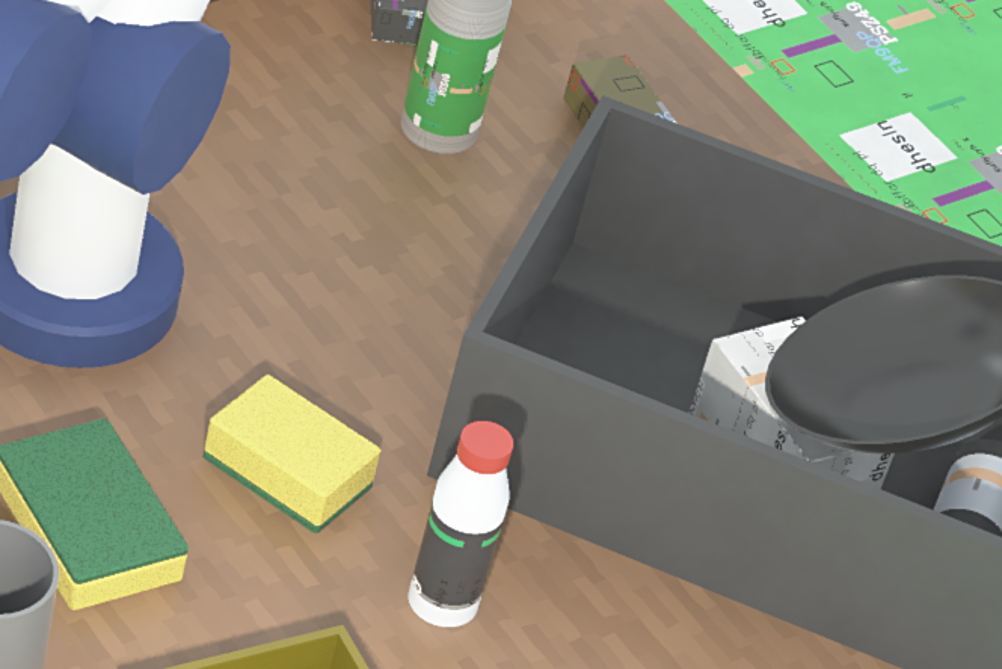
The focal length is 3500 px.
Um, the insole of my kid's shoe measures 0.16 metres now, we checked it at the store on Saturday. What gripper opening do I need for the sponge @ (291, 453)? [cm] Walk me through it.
Distance ≈ 211.1 cm
Opposite edges: (261, 496), (320, 409)
Size in the image = √((320 − 261)² + (496 − 409)²) = 105 px
Physical size = distance × size in the image ÷ focal length = 211.1 × 105 ÷ 3500 = 6.3 cm
